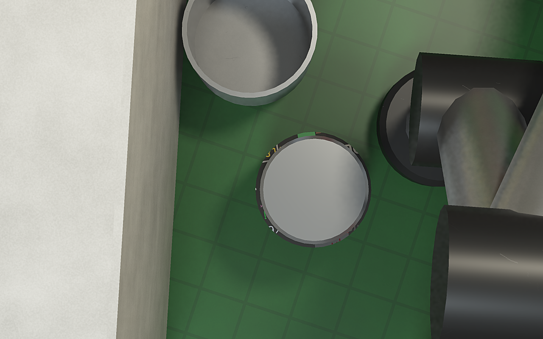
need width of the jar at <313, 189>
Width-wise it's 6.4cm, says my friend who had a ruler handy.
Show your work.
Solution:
Physical size = 6.4 cm (given)
So the width is 6.4 cm.
